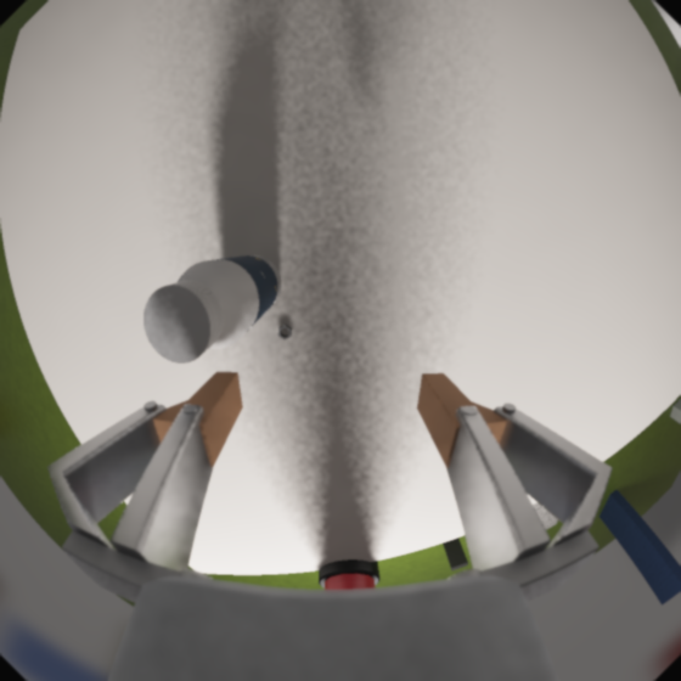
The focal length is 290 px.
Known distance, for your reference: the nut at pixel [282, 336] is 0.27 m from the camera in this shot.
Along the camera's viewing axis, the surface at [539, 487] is 0.081 m out.
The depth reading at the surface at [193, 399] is 0.111 m.
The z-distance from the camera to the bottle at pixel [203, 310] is 0.118 m.
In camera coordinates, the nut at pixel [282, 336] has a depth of 0.27 m.
